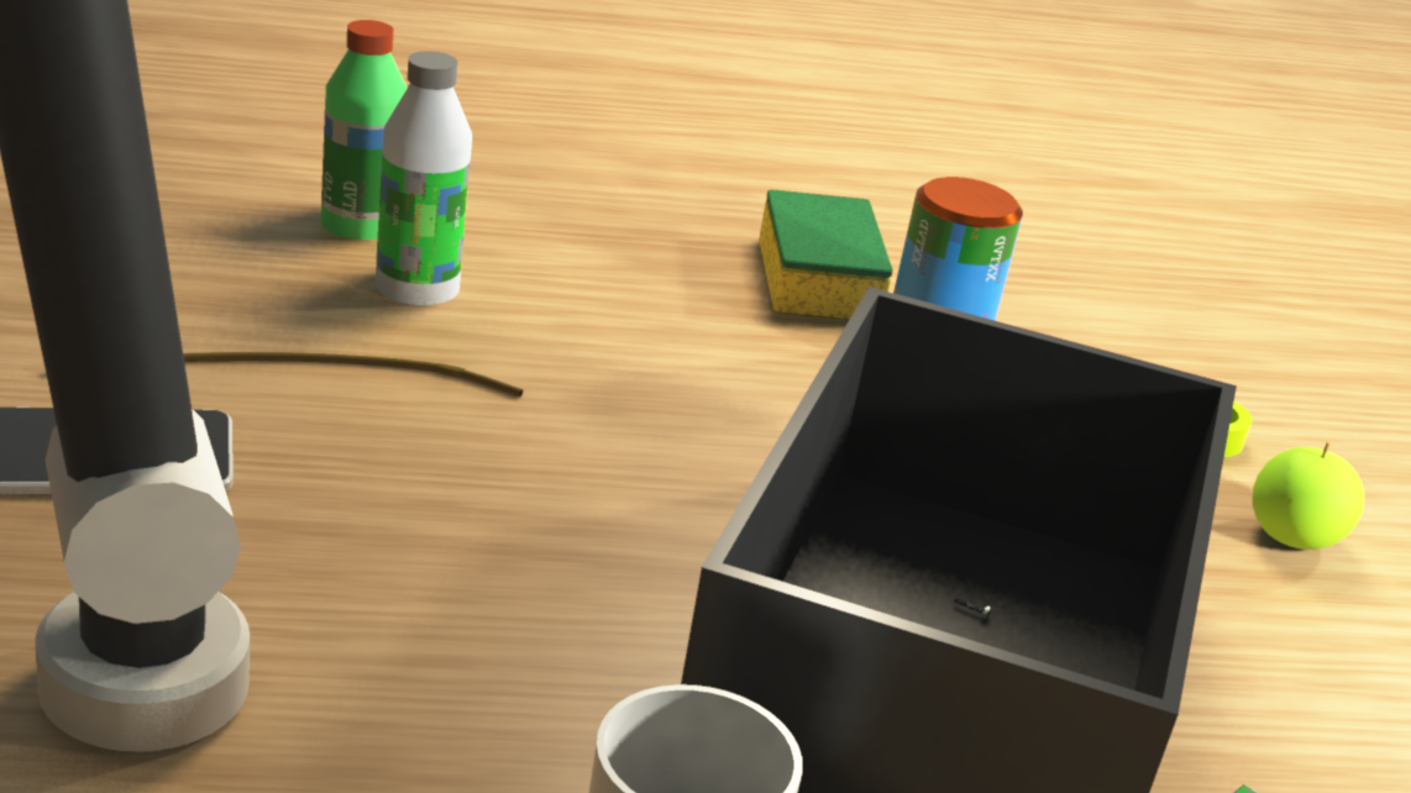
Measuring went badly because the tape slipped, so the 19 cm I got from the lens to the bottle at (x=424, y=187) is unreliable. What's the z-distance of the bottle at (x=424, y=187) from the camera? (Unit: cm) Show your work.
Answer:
Actual span: about 16.0 cm
Endpoints: (417, 304), (432, 50)
Apparent span = sqrt((432 - 417)^2 + (304 - 50)^2) = 254 px
Focal length: about 1890 px
Distance from the camera = focal length * actual span / apparent span = 1890 * 16.0 / 254 = 119.1 cm
